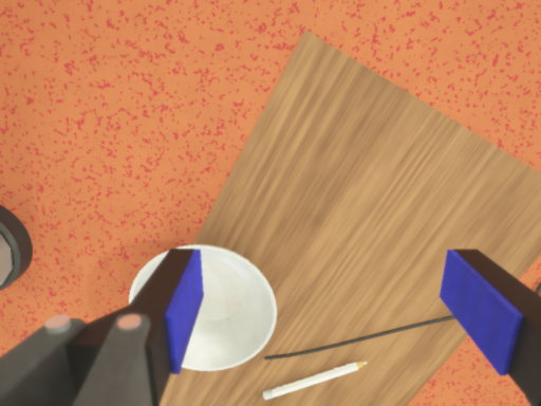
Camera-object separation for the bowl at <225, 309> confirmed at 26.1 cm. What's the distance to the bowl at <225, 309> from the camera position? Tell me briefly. 26.1 cm from the camera.
